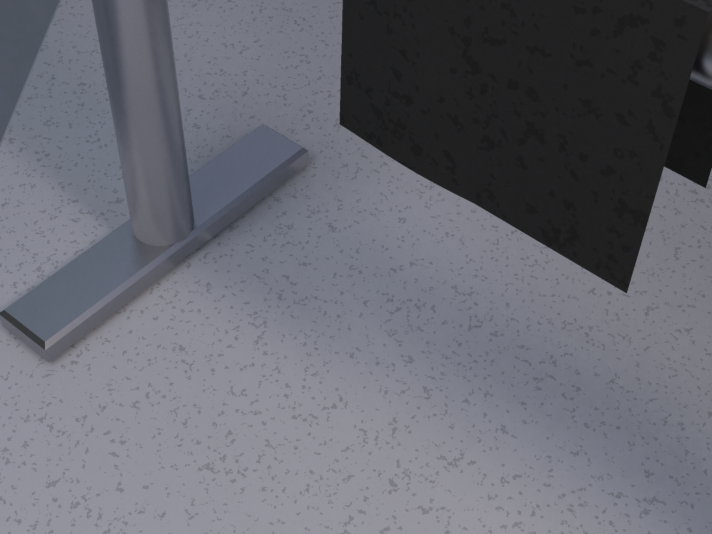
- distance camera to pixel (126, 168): 501mm
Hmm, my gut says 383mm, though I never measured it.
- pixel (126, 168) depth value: 501mm
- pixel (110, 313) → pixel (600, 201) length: 261mm
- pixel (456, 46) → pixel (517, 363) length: 209mm
